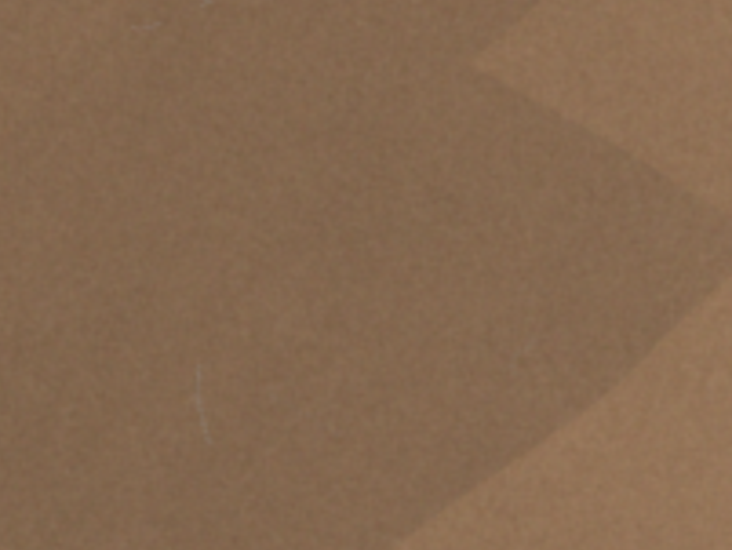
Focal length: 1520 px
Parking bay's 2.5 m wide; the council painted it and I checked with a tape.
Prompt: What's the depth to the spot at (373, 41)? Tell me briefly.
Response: 0.259 m.

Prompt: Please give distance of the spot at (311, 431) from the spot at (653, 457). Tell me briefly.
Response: roughly 0.051 m

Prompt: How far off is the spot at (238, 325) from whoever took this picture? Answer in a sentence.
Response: That's 0.238 m.

